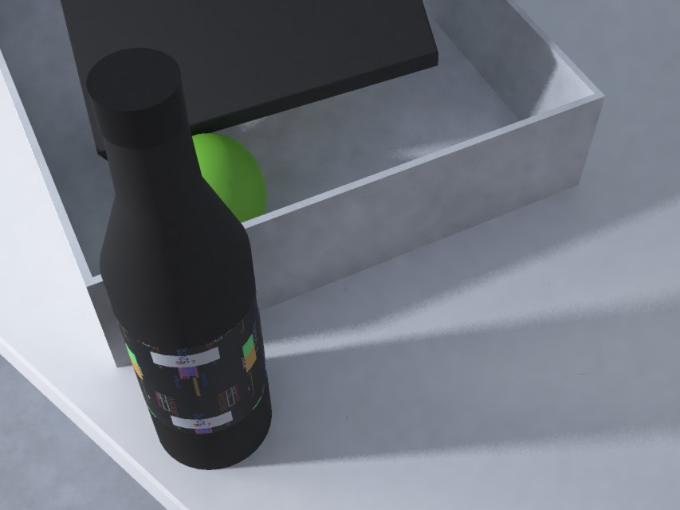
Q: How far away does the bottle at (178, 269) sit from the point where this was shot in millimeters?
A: Estimated at 342mm.
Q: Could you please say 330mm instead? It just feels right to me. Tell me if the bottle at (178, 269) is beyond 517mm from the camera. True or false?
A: False
